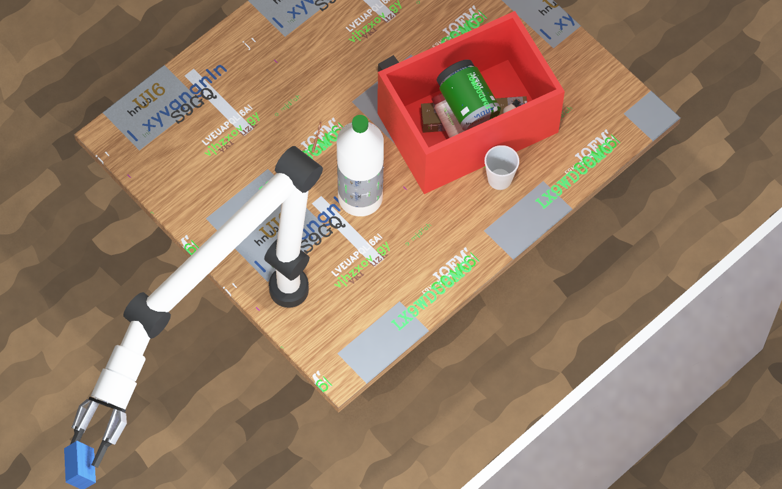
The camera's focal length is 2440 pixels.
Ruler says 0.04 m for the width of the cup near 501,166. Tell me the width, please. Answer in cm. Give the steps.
Physical size = 4.0 cm (given)
There's nothing to calculate: the width is 4.0 cm.
